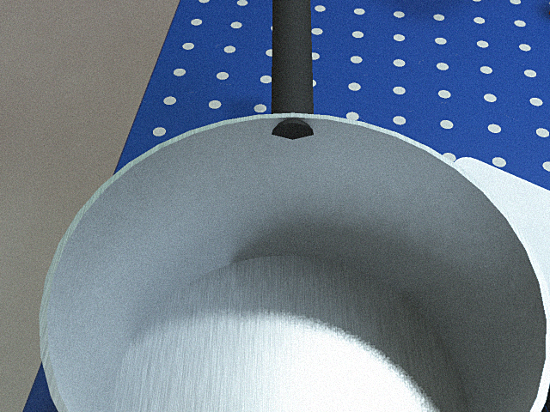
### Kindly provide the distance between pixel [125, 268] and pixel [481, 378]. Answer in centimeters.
18.6 centimeters

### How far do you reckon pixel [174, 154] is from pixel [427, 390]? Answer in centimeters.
18.2 centimeters

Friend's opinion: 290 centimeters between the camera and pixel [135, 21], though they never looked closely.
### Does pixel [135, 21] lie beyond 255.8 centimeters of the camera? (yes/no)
no

